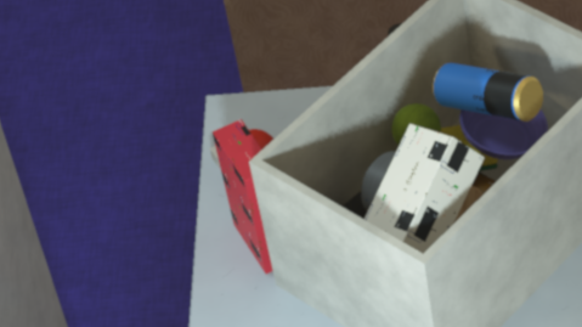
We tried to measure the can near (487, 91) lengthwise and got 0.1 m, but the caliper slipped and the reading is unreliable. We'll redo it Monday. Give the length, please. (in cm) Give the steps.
Distance from the camera ~ 266.9 cm
Edge pixels: (434, 81), (542, 101)
Span in the image = sqrt((542 - 434)**2 + (101 - 81)**2) = 110 px
Focal length ~ 2260 px
True span = distance from the camera * span in the image / focal length = 266.9 * 110 / 2260 = 13.0 cm
